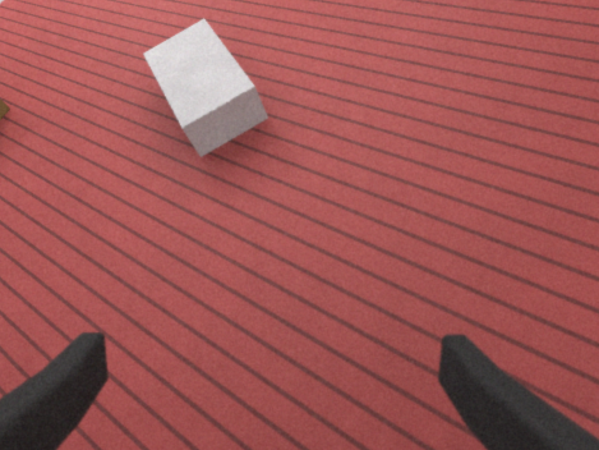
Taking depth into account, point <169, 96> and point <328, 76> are 3.3 in apart.
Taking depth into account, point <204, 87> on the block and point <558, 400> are 7.7 in apart.
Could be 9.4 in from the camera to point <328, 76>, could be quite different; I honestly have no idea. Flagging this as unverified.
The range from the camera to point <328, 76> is 9.9 in.
